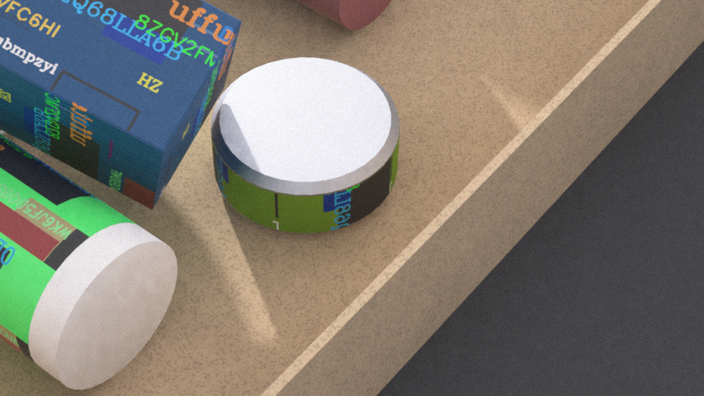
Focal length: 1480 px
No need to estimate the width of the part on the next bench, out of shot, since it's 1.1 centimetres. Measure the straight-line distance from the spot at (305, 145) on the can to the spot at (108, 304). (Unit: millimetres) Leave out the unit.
122

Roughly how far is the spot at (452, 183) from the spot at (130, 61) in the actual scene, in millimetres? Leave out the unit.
172

